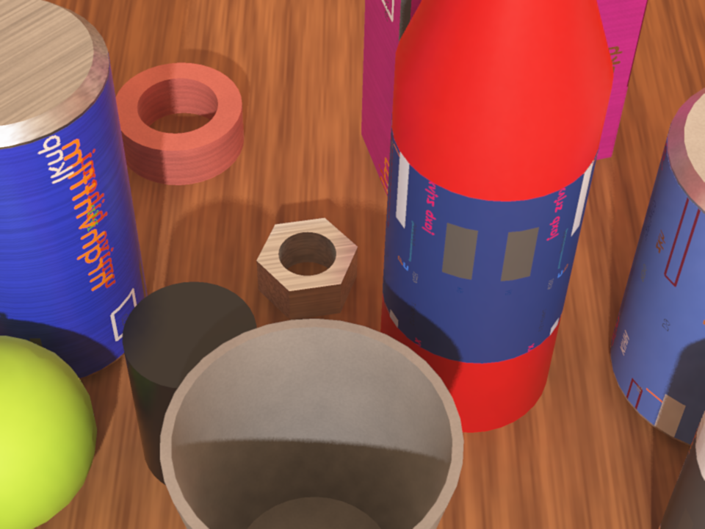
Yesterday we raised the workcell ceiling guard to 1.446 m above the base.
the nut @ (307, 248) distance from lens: 0.491 m.
